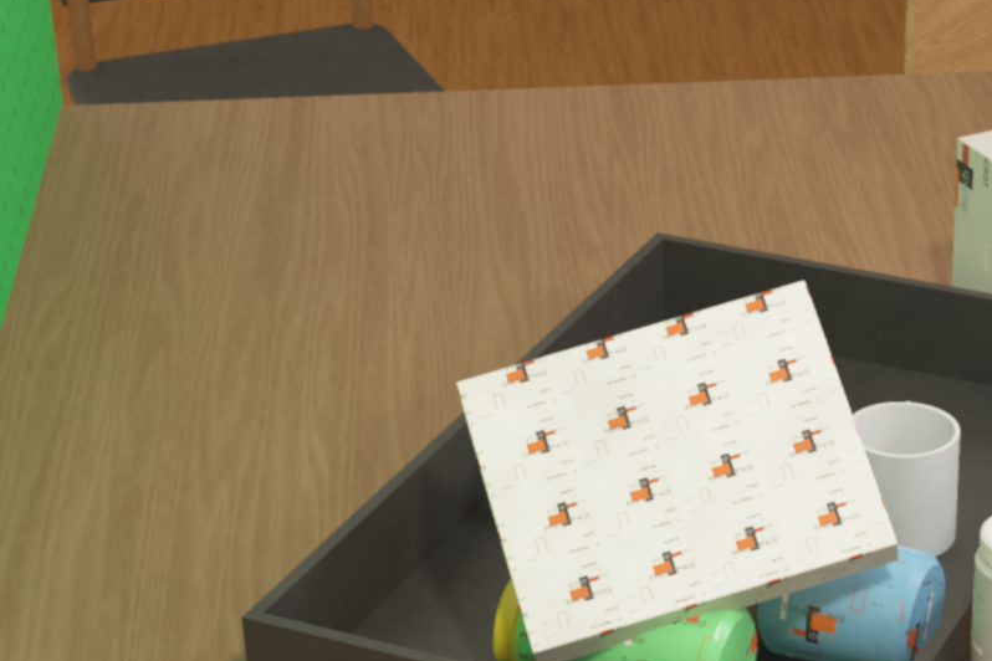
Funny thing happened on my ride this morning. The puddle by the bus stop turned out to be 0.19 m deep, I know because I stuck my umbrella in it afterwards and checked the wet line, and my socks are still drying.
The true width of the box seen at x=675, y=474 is 0.23 m.
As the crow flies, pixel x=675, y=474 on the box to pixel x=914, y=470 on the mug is 0.21 m.
